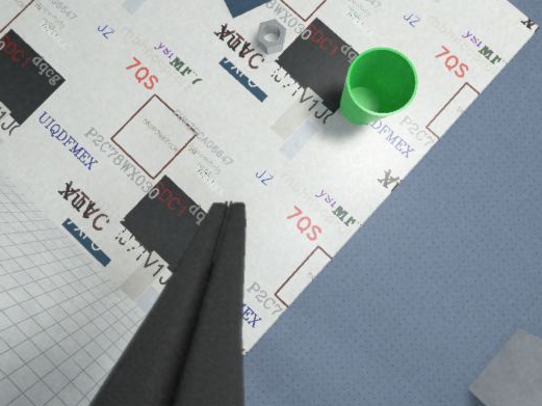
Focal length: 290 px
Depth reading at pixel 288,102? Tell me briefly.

Maybe 418 mm.

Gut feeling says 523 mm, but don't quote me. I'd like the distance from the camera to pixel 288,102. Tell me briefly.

418 mm from the camera.

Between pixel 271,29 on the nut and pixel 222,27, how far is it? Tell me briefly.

Looks like 74 mm.

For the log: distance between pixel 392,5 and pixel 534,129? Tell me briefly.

About 1046 mm, straight-line.

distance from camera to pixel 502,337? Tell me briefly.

Looks like 1090 mm.

